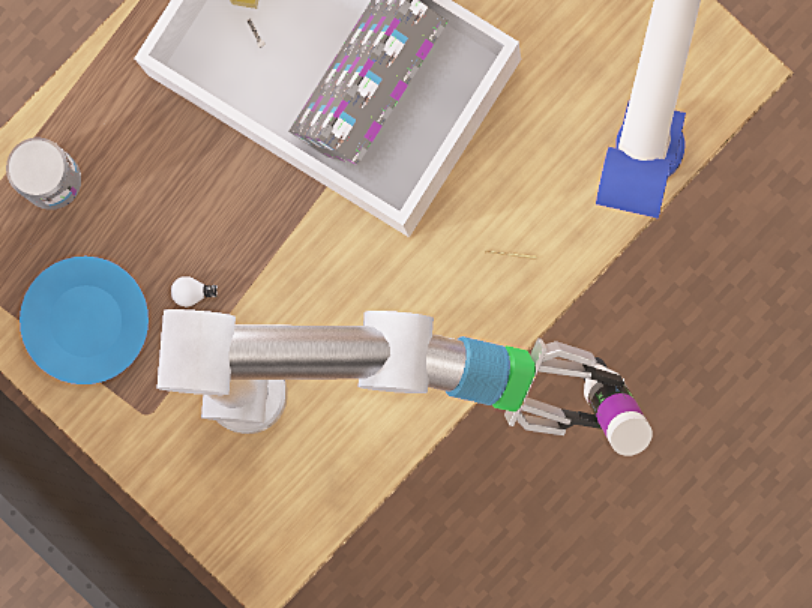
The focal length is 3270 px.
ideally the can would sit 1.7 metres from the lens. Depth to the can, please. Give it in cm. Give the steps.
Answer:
True size ~ 9.5 cm
Endpoints: (13, 150), (73, 195)
Size in pixels = sqrt((73 - 13)**2 + (195 - 150)**2) = 75 px
Distance = focal length * true size / size in pixels = 3270 * 9.5 / 75 = 414.2 cm
